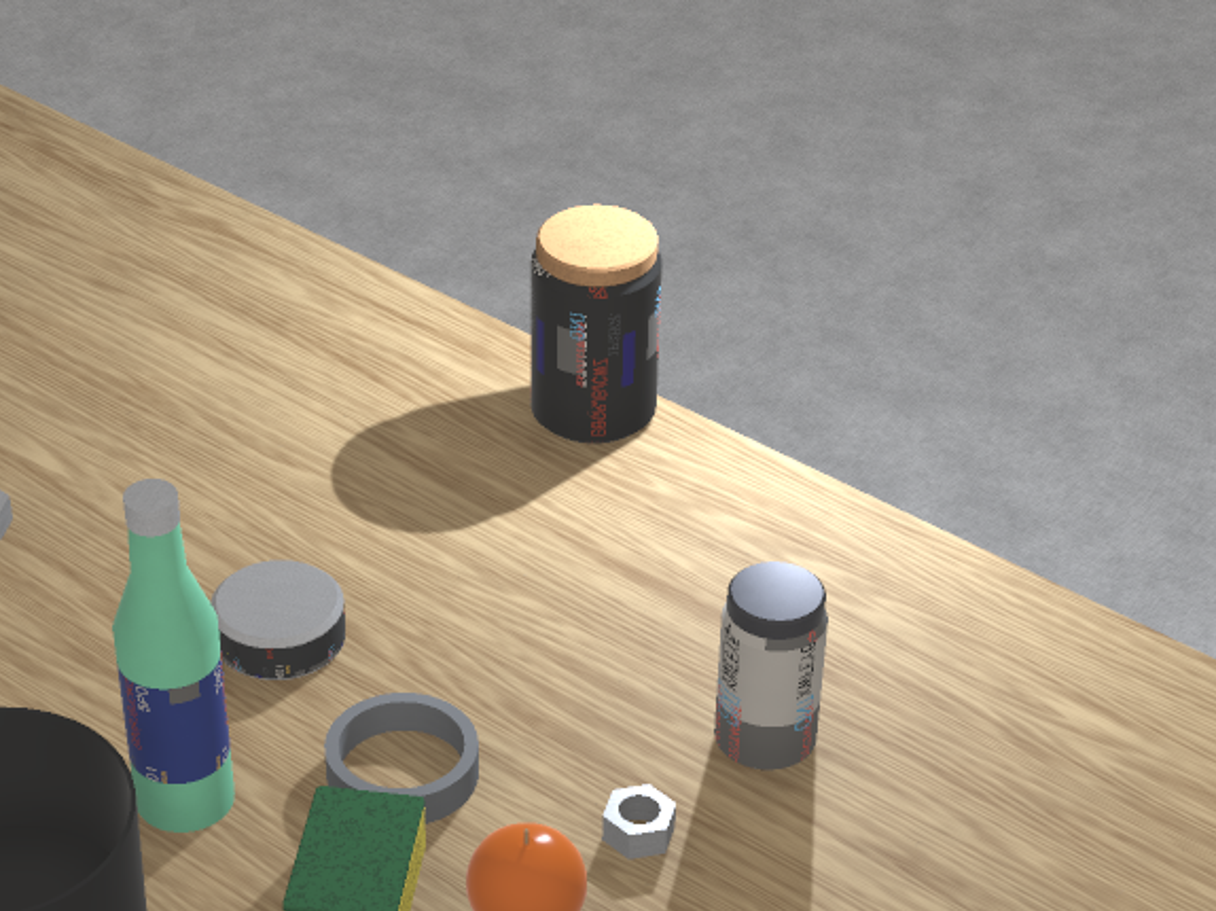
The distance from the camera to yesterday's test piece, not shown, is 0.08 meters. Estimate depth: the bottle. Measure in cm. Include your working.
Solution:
True size ≈ 5.7 cm
Opposite edges: (118, 661), (219, 649)
Apparent size = sqrt((219 - 118)^2 + (661 - 649)^2) = 102 px
Focal length ≈ 2750 px
Distance = focal length * true size / apparent size = 2750 * 5.7 / 102 = 153.7 cm
